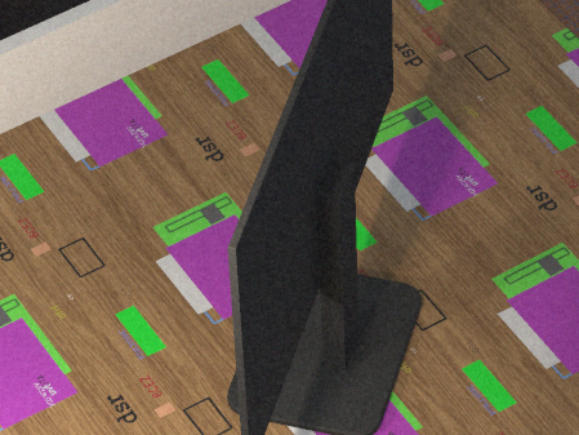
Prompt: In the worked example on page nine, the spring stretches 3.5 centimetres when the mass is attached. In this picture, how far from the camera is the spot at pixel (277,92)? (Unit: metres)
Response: 3.75

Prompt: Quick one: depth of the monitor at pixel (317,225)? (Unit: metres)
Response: 3.29

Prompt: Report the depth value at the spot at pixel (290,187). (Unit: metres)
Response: 3.14

